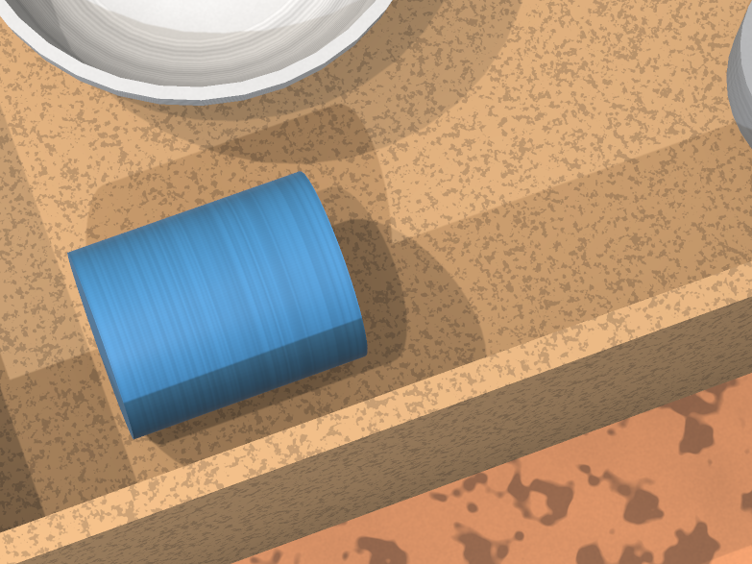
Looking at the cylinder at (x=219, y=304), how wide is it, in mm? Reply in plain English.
About 53 millimeters across.
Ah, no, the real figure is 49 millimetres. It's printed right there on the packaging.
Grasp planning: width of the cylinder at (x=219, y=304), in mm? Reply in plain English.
The stated value is 49 millimeters.
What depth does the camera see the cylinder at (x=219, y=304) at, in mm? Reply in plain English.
The camera is 505 millimeters from the cylinder at (x=219, y=304).
